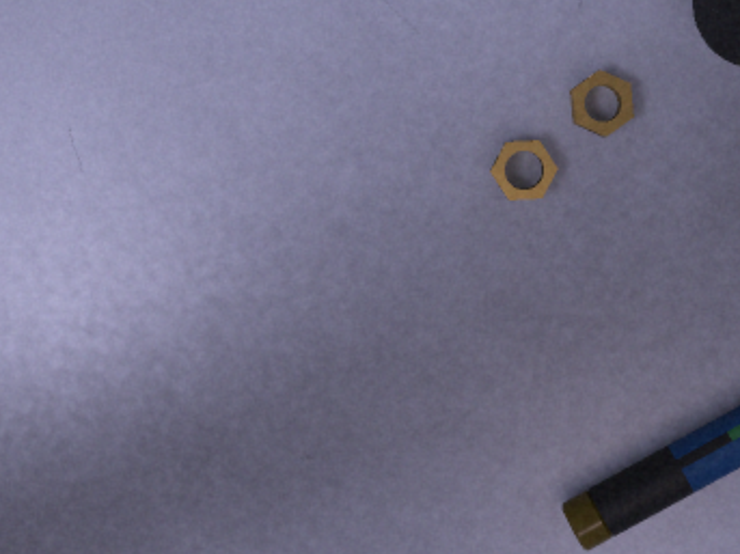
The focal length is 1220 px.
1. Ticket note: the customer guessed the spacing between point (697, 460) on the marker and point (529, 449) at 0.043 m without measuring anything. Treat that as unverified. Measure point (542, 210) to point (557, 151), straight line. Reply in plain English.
approx 0.02 m
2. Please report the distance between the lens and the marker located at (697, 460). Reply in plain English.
0.396 m or so.
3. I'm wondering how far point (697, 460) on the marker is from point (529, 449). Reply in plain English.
About 0.057 m.
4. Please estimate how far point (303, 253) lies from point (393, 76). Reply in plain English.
Around 0.067 m, point to point.
